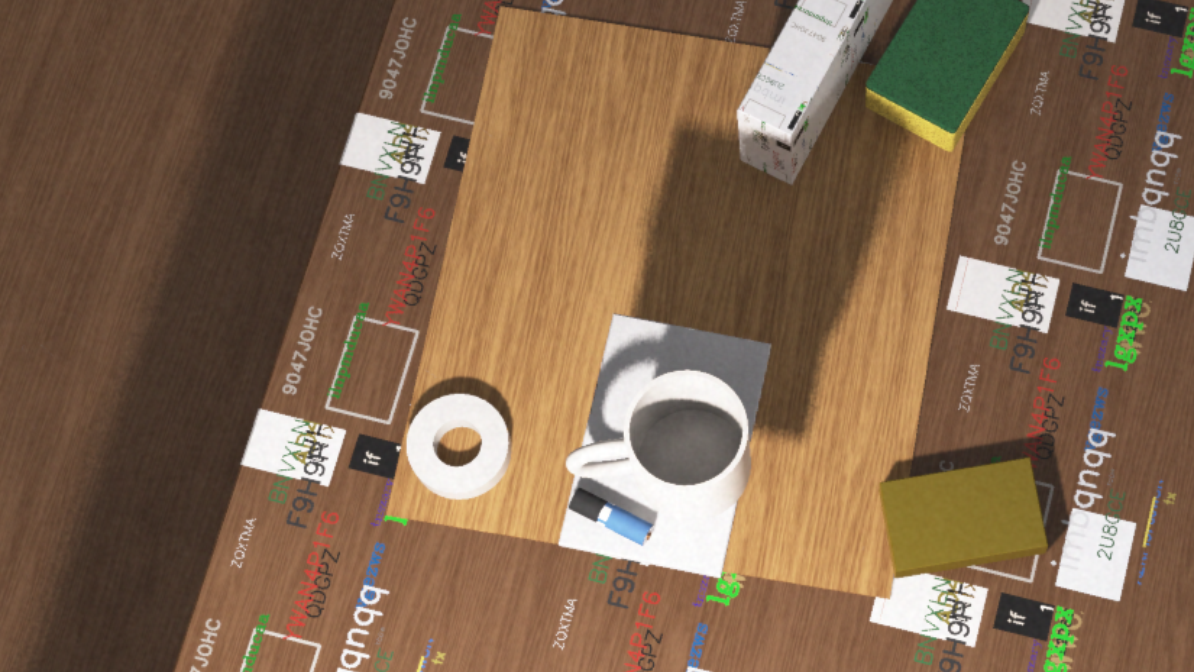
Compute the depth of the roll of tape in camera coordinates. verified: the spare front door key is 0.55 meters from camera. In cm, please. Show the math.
True span ≈ 7.0 cm
Opposite edges: (422, 409), (496, 483)
Span in the image = √((496 - 422)² + (483 - 409)²) = 105 px
Focal length ≈ 2490 px
Depth = focal length × true span / span in the image = 2490 × 7.0 / 105 = 166.0 cm
